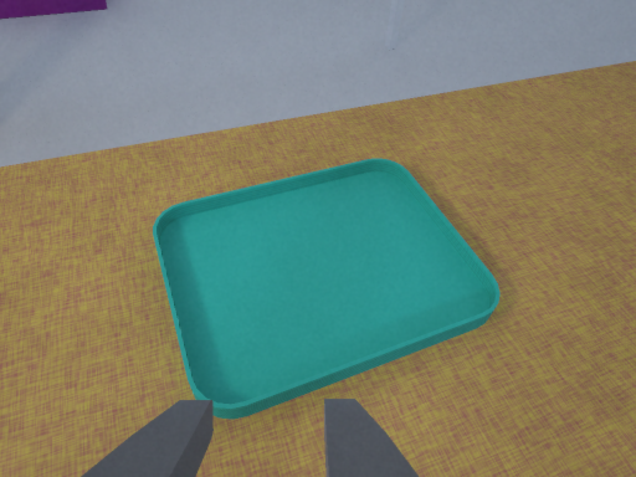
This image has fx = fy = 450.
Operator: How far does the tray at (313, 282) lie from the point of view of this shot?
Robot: ~39.2 cm
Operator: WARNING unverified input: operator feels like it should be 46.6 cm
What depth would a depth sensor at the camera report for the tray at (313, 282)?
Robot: ~39.2 cm
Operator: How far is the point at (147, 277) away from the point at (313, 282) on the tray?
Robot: ~14.3 cm
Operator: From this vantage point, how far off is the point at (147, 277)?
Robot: ~39 cm
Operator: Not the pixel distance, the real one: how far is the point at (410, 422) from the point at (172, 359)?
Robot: ~18.1 cm
